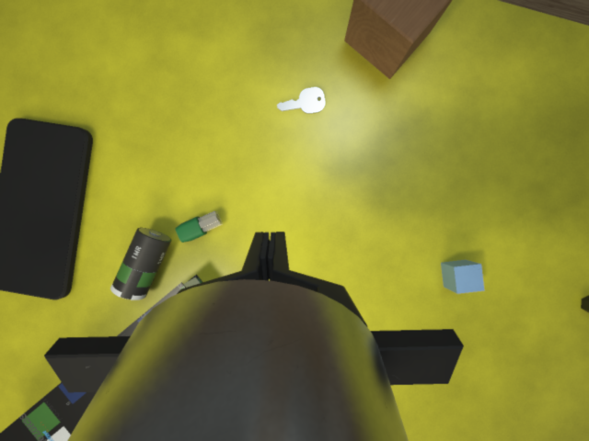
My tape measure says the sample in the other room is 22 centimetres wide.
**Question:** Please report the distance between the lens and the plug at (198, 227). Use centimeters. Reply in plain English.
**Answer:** About 21.7 centimetres from the camera.

